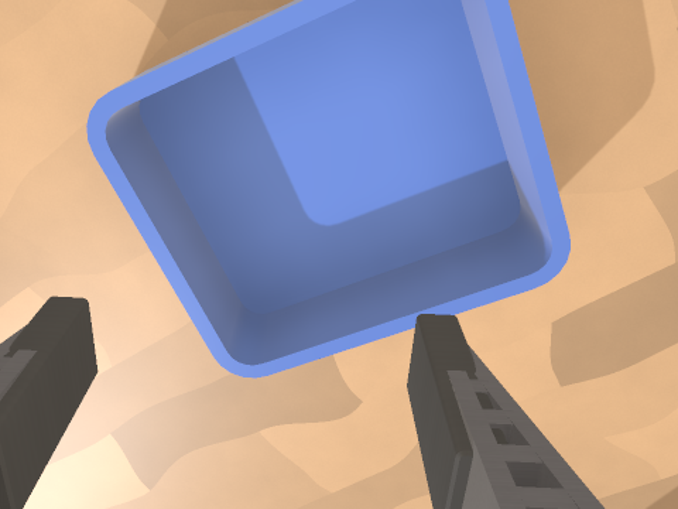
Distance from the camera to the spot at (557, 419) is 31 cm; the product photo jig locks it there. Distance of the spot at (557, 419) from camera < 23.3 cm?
no
